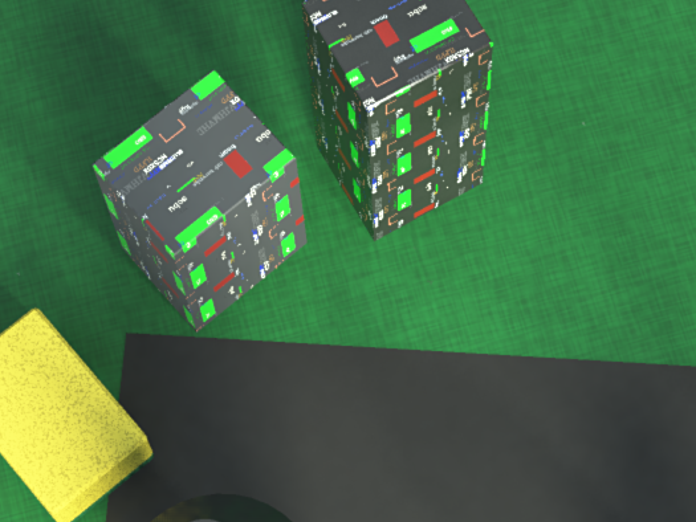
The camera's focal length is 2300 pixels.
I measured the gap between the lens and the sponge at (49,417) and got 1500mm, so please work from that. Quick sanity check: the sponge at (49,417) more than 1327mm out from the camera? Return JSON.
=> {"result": true}
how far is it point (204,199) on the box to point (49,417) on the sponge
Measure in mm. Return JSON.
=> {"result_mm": 188}
